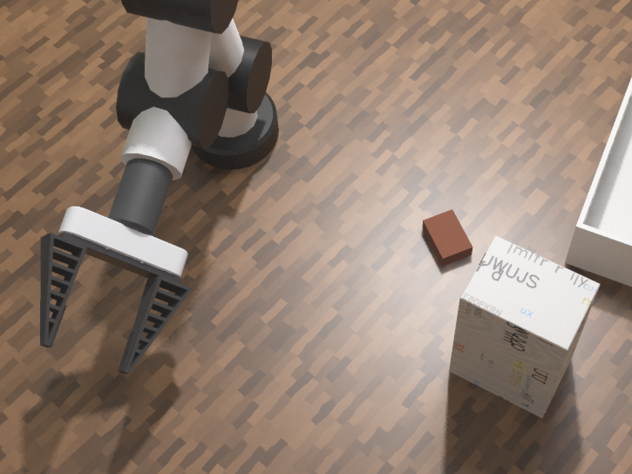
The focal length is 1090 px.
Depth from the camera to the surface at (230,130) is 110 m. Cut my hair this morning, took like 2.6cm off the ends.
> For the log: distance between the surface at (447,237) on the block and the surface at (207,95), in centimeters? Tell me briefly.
Roughly 28.9cm in a straight line.
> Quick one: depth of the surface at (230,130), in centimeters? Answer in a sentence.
That 110 m doesn't fit this picture. I'd estimate 114.4cm.
